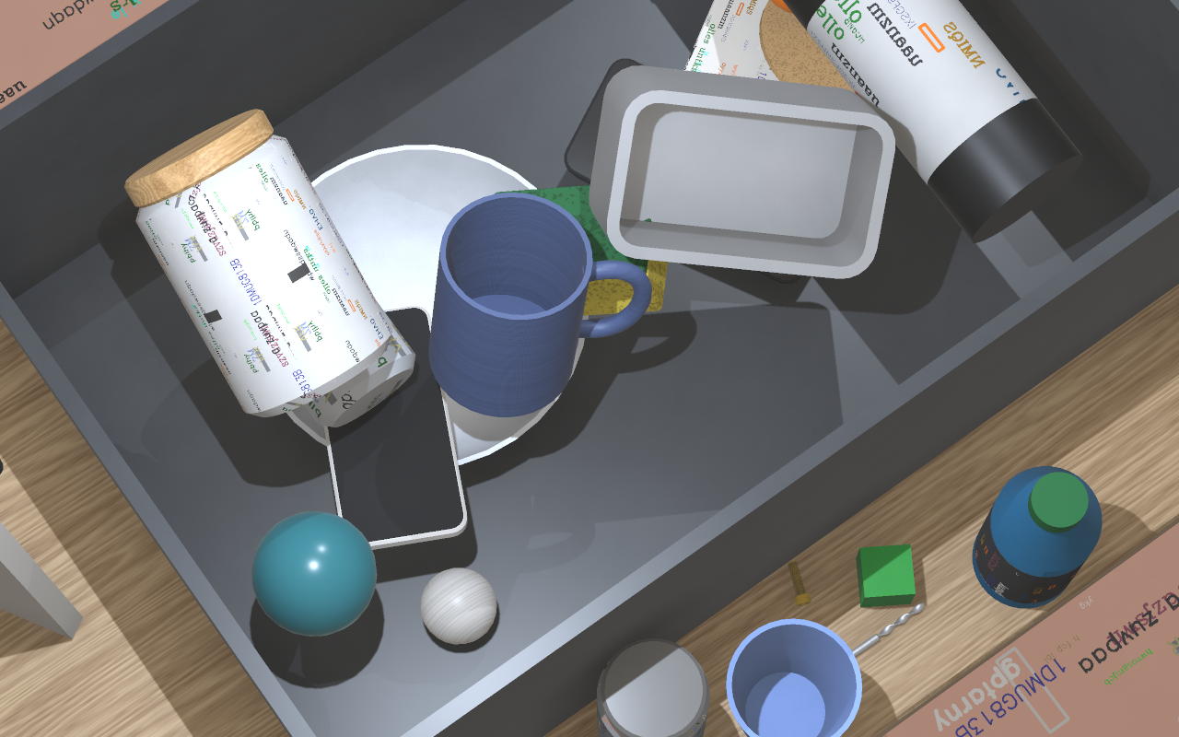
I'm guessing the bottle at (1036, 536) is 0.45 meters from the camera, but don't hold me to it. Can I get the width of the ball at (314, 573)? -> 0.07 meters.
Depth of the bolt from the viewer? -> 1.69 meters.
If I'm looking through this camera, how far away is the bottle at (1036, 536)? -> 1.58 meters.
